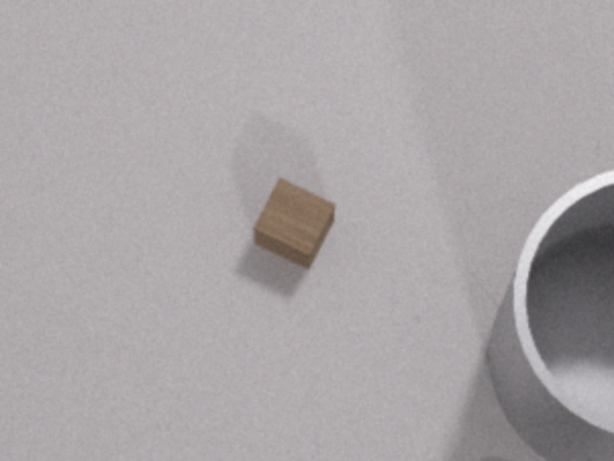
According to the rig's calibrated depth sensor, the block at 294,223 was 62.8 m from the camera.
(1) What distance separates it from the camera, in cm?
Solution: It looks closer to 62.8 cm, so I'd double-check that 62.8 m.
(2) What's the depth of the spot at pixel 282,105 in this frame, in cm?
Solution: ~65.8 cm
